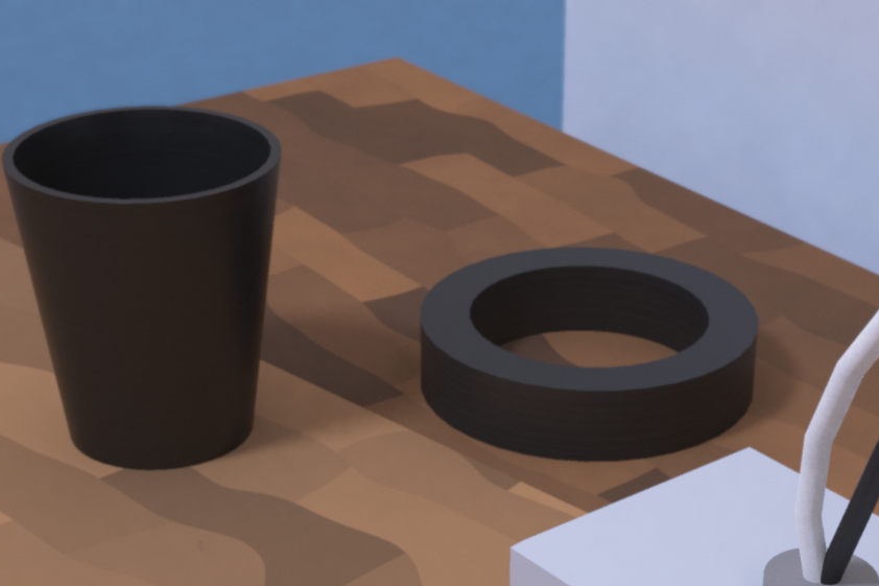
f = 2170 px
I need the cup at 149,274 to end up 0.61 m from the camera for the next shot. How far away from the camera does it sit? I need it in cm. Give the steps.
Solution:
Actual size ≈ 6.5 cm
Opposite edges: (33, 287), (266, 287)
Apparent size = 266 − 33 = 233 px
Distance = focal length × actual size ÷ apparent size = 2170 × 6.5 ÷ 233 = 60.5 cm
